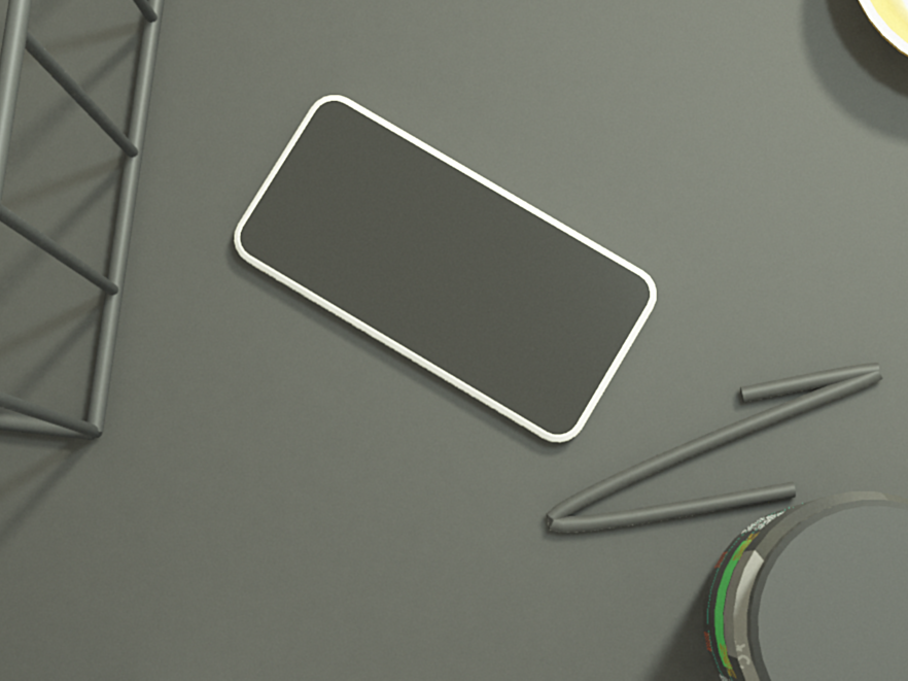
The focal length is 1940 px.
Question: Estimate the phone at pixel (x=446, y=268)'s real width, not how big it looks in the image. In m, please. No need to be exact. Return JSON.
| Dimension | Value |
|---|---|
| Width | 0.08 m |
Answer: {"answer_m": 0.08}

